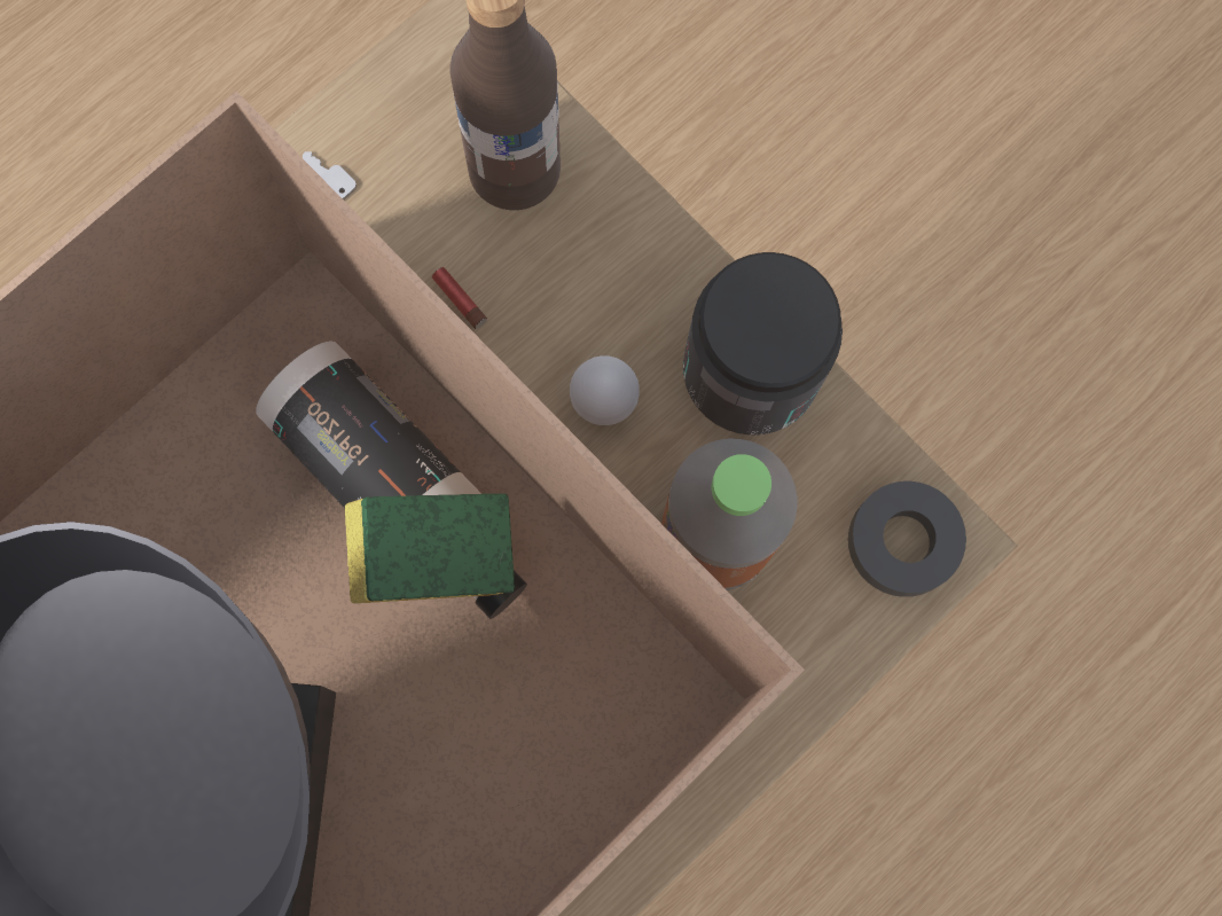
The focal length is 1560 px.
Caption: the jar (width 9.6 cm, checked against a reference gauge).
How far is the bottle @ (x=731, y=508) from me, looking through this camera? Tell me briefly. The depth at the bottle @ (x=731, y=508) is 91.8 cm.
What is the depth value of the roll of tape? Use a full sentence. Seen from the camera, the roll of tape lies at a depth of 108.5 cm.
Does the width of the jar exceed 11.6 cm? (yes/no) no
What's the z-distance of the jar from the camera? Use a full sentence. Relative to the camera, the jar sits at a depth of 100.4 cm.
